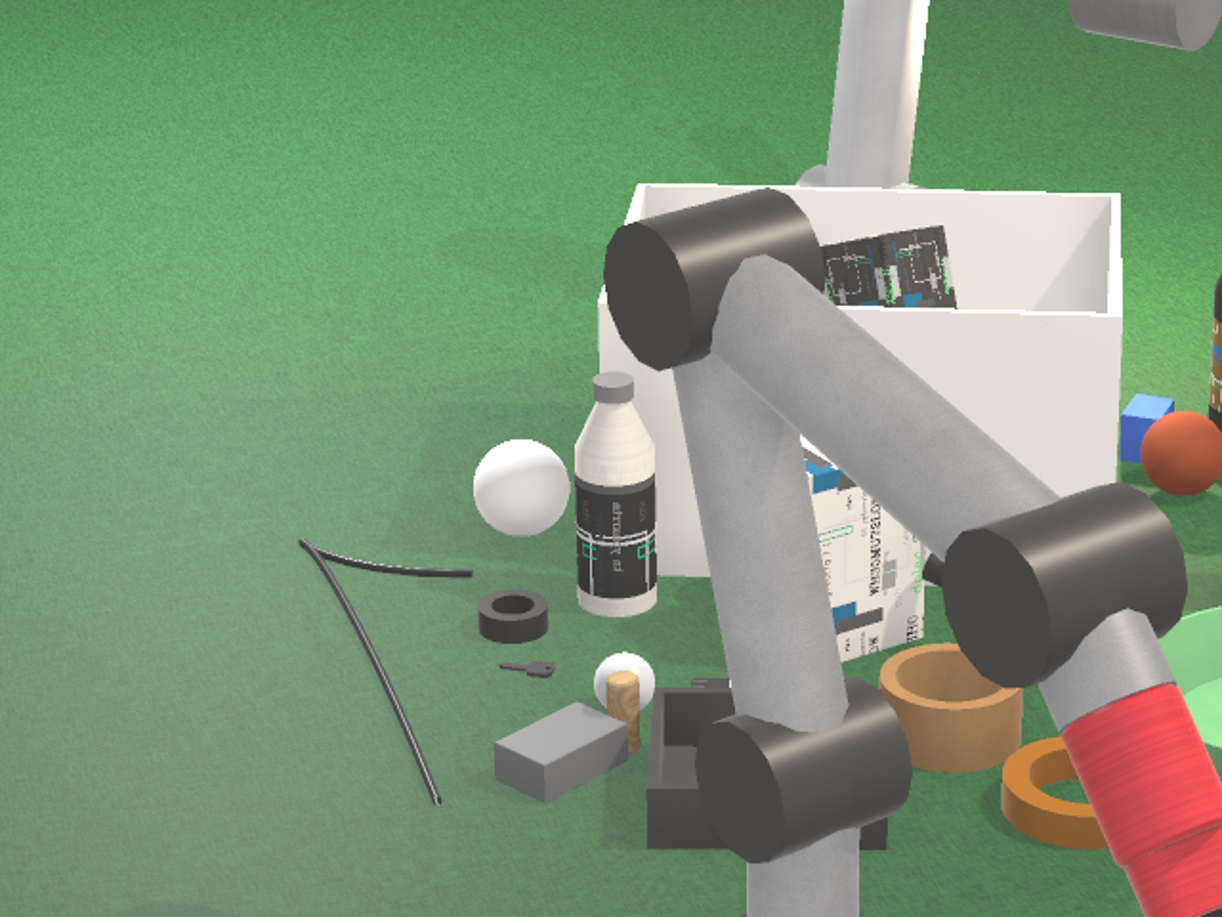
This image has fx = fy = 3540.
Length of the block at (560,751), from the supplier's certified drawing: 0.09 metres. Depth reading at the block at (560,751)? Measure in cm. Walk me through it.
Physical span ≈ 9.0 cm (as stated)
Endpoints: (501, 782), (621, 722)
Span in the image = √((621 - 501)² + (782 - 722)²) = 134 px
Distance = focal length × physical span / span in the image = 3540 × 9.0 / 134 = 237.8 cm
